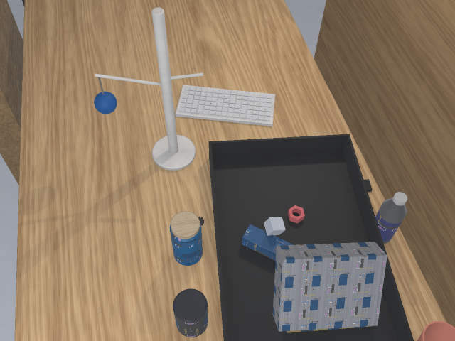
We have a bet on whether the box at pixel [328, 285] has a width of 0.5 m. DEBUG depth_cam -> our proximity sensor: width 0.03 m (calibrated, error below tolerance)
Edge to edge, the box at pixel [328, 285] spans 0.23 m.
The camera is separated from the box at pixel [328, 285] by 0.97 m.
